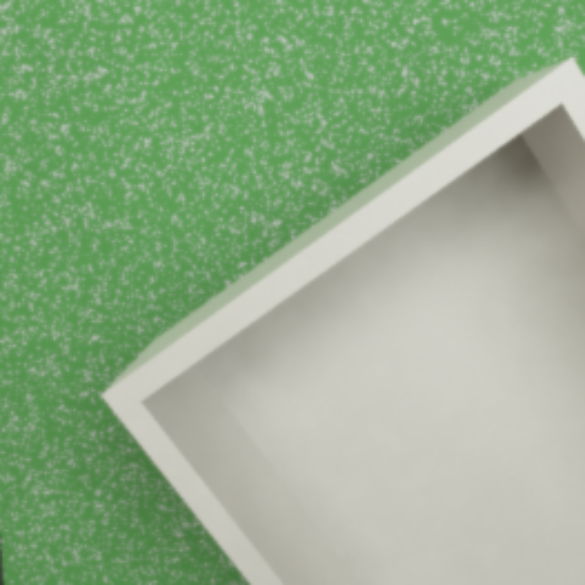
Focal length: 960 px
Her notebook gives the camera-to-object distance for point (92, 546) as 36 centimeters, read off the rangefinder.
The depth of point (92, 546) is 36 centimeters.
